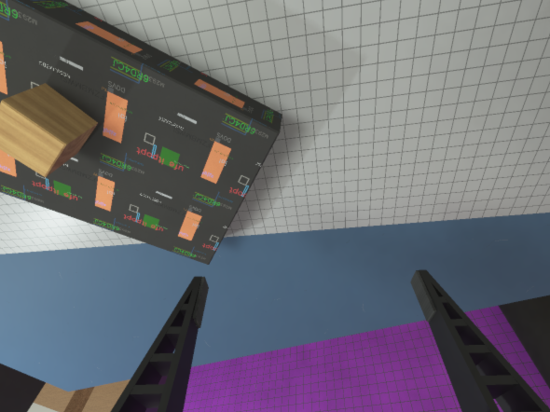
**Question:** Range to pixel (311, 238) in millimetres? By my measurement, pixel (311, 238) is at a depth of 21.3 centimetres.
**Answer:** 213 mm

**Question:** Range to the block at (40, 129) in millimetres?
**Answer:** about 116 mm

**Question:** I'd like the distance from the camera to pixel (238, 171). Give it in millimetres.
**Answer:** about 151 mm

